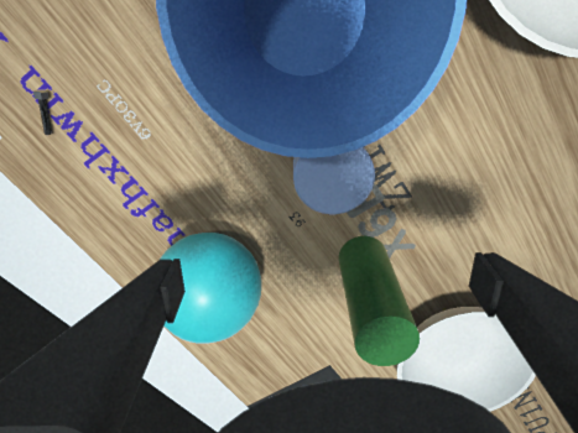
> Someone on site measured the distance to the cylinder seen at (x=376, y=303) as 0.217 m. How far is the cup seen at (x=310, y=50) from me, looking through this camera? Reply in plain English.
The camera is 0.225 m from the cup seen at (x=310, y=50).
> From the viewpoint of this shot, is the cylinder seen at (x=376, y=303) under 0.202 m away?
No
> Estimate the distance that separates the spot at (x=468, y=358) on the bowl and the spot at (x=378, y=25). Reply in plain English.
Straight line: 0.262 m.
